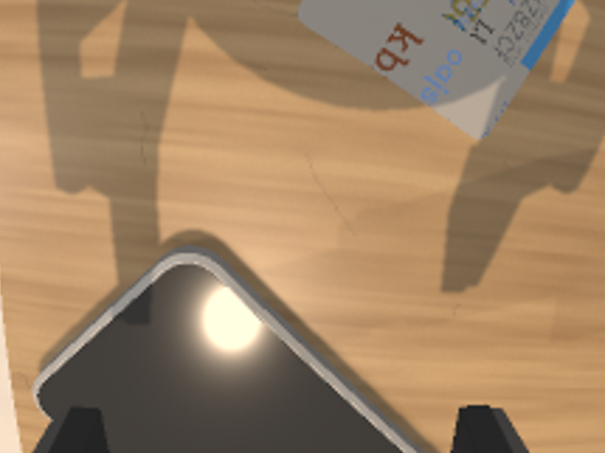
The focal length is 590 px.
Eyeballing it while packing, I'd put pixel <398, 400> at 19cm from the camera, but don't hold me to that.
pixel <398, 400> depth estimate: 16.2cm
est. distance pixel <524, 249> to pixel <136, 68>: 10.7cm
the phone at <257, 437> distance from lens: 15.5cm
